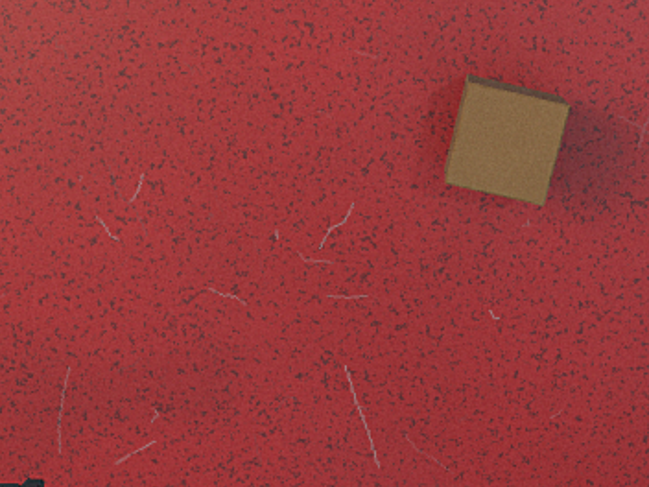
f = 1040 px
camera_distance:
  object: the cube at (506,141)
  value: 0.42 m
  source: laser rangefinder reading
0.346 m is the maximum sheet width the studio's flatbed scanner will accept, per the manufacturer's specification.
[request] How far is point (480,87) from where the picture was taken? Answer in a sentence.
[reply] The depth is 0.416 m.
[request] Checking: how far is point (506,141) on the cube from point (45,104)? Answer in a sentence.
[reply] It comes to 0.207 m.
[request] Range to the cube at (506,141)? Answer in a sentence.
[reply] The answer is 0.42 m.
